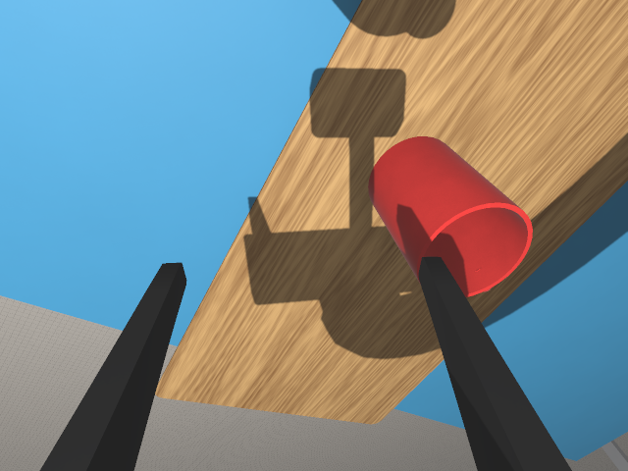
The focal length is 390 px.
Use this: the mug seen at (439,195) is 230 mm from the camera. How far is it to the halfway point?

115 mm.

